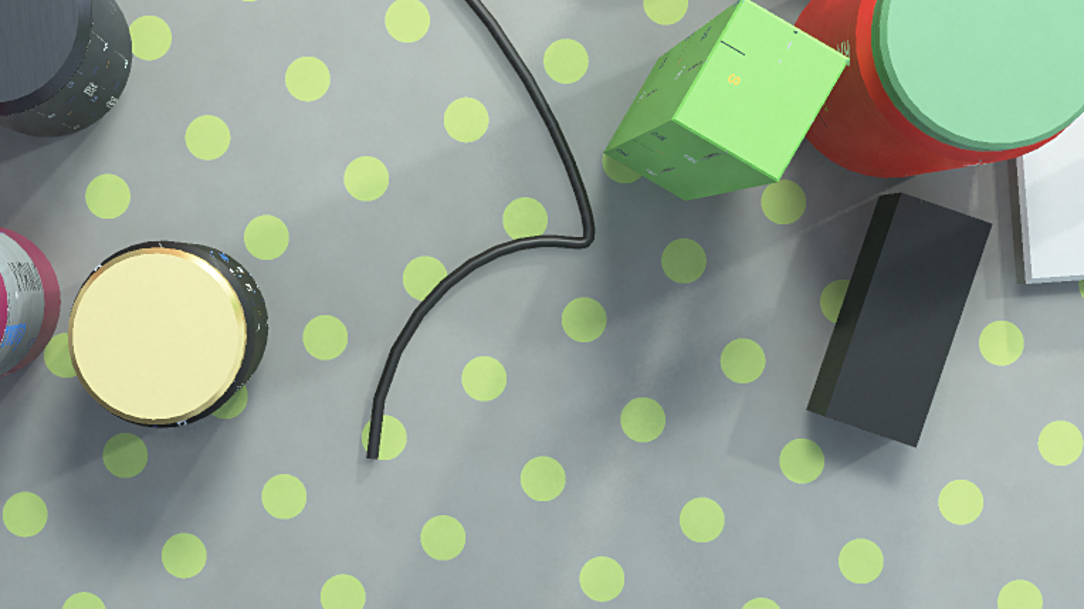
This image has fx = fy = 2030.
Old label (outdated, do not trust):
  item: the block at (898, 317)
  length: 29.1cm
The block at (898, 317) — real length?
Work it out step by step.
Distance from the camera ~ 76.2 cm
Edge pixels: (861, 427), (937, 204)
Apparent size = sqrt((937 - 861)**2 + (427 - 204)**2) = 236 px
Physical size = distance from the camera * apparent size / focal length = 76.2 * 236 / 2030 = 8.9 cm
